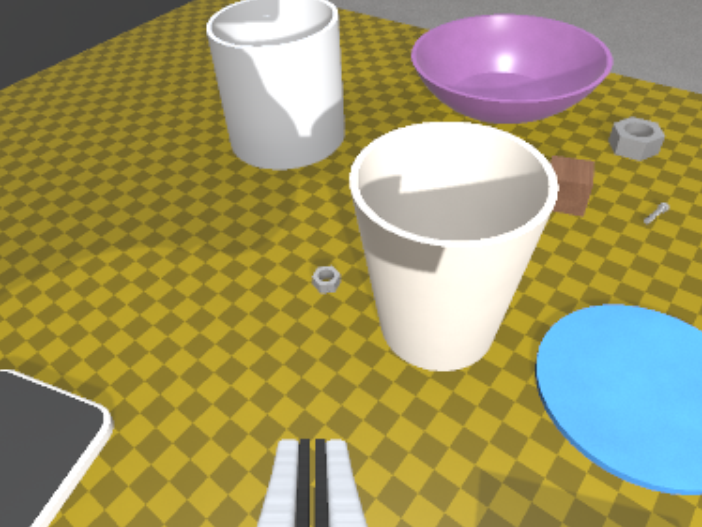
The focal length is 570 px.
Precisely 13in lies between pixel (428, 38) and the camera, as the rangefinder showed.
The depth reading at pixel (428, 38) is 13in.
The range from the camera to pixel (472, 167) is 7.8in.
